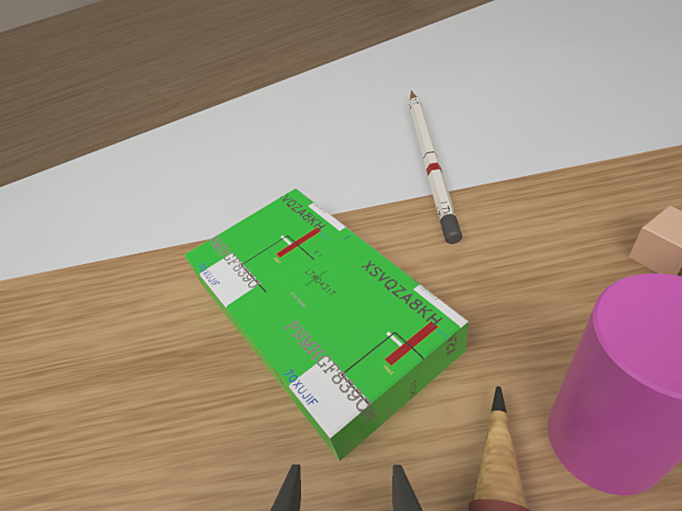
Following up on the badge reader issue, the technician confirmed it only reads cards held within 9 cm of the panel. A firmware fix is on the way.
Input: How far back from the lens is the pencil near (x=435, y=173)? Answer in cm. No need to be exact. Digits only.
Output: 25
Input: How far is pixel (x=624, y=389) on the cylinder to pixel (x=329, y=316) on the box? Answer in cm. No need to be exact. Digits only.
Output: 10
